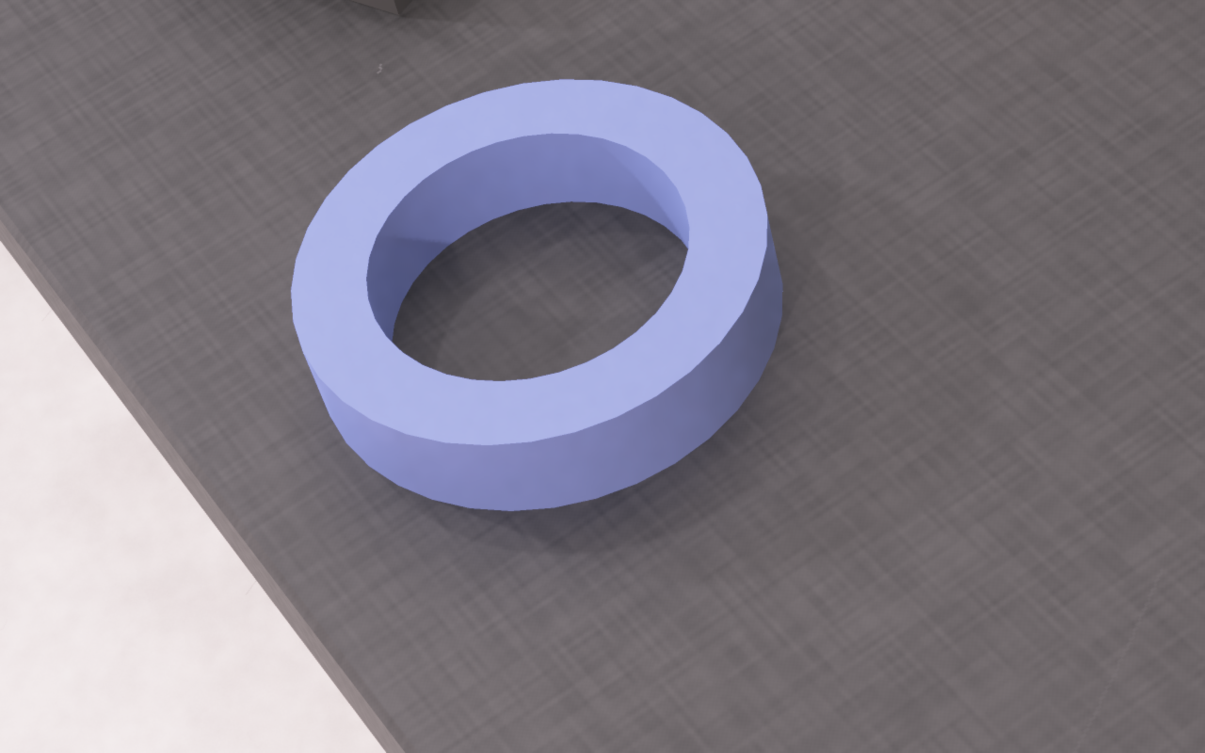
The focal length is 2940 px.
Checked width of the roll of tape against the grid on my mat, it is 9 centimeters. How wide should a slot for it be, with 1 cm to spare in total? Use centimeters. 10 cm
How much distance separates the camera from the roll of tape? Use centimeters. 52.7 cm
